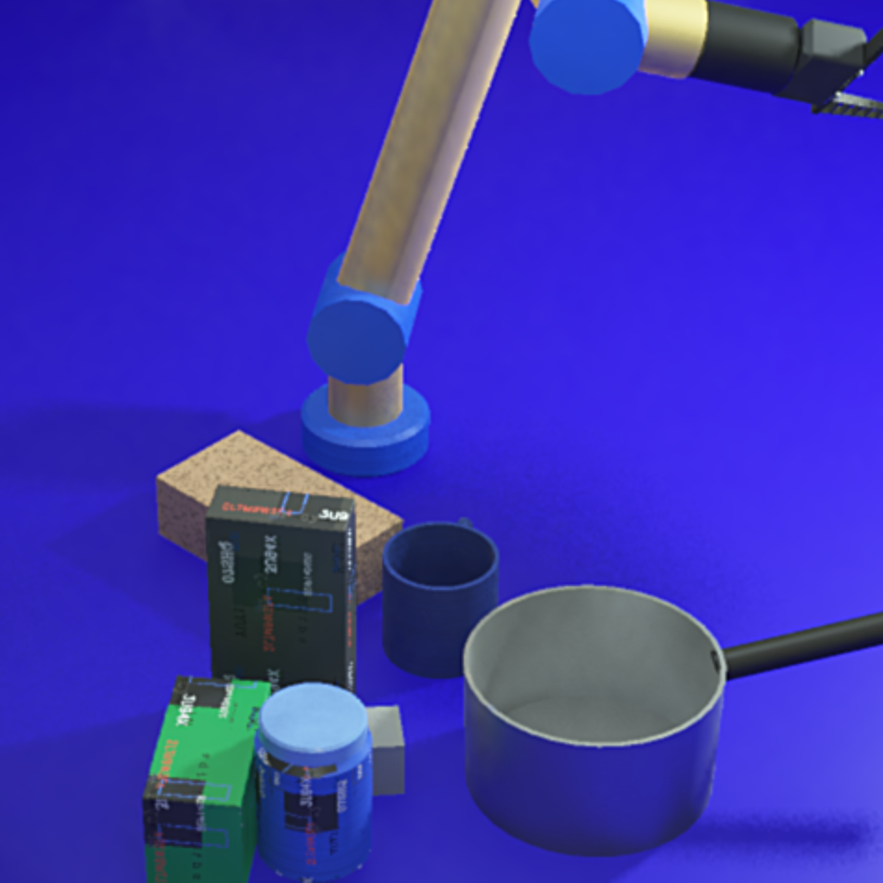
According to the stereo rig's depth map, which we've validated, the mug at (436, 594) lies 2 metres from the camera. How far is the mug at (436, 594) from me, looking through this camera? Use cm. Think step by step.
Depth = 200.0 cm, as given
Answer: 200.0 cm
